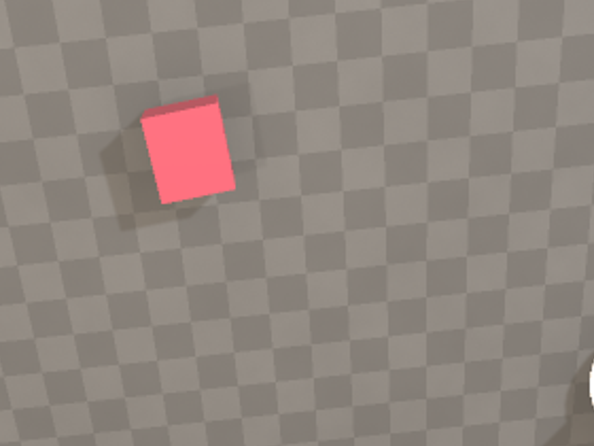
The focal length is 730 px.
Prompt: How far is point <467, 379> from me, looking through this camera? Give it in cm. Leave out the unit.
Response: 41.5

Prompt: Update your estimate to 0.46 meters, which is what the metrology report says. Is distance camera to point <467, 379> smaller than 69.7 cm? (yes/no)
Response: Yes

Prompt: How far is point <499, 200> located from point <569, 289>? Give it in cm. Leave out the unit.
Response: 7.4

